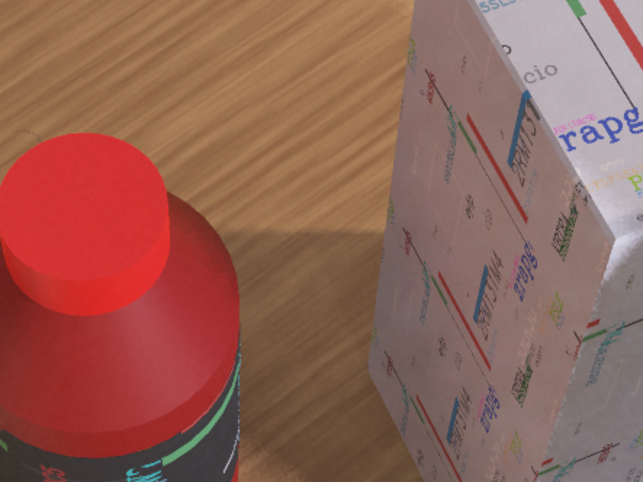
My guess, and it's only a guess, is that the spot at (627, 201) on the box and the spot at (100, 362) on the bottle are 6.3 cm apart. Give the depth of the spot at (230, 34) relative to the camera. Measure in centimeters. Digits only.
52.2
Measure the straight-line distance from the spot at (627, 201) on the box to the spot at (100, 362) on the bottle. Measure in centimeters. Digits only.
11
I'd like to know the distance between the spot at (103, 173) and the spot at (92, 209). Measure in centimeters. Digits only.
0.8
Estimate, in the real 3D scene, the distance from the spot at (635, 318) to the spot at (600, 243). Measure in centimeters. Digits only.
2.9
